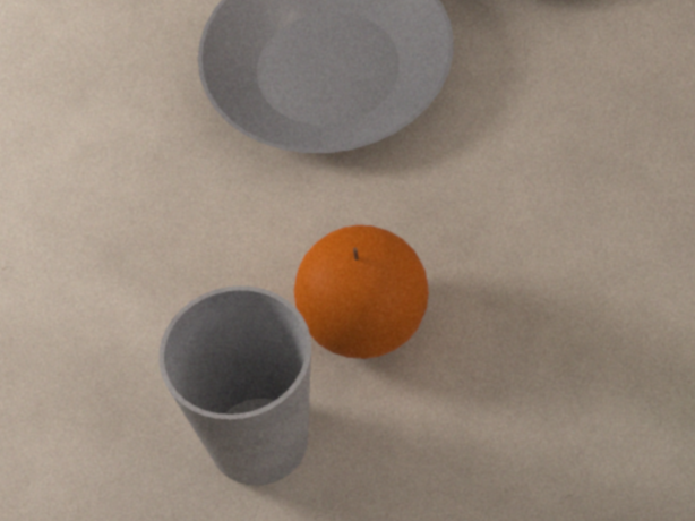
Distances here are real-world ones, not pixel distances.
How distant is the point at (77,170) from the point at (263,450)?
28.4 cm or so.
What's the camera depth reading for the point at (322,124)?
About 126.1 cm from the camera.
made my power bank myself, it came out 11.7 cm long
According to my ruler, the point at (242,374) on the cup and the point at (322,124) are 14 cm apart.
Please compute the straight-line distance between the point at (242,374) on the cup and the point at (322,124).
It's 14 cm, as stated.
